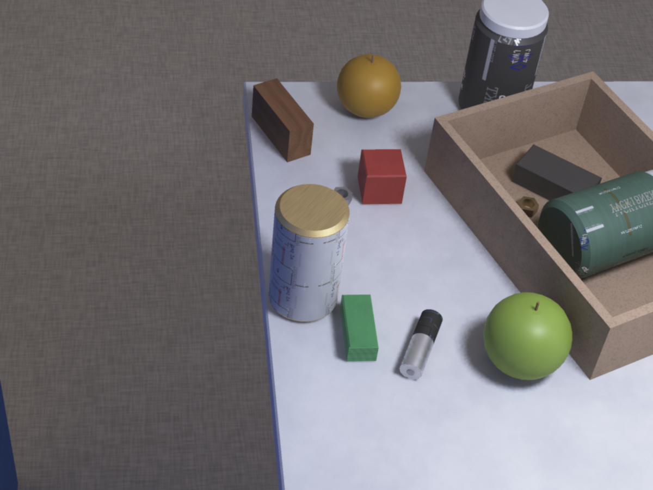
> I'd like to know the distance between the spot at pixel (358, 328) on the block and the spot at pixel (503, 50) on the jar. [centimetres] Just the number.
35.4
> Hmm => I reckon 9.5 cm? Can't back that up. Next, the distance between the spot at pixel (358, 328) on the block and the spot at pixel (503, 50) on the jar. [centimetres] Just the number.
35.4
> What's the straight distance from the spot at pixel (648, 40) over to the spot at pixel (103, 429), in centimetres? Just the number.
160.1
